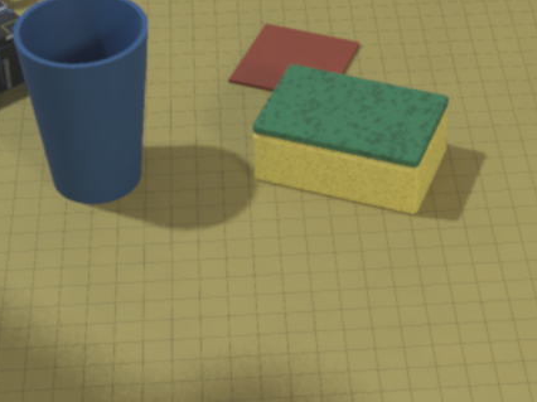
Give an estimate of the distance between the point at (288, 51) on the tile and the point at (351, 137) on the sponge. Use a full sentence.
A straight line from the point at (288, 51) on the tile to the point at (351, 137) on the sponge would be 13.6 centimetres long.

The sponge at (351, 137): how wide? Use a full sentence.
The true width of the sponge at (351, 137) is 6.7 centimetres.

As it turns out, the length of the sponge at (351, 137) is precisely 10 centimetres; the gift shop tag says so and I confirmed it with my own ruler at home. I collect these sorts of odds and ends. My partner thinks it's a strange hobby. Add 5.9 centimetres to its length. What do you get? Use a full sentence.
Going by the figure you gave, it's 15.9 centimetres.

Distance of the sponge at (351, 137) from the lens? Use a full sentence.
The sponge at (351, 137) has a depth from the camera of 86.6 centimetres.

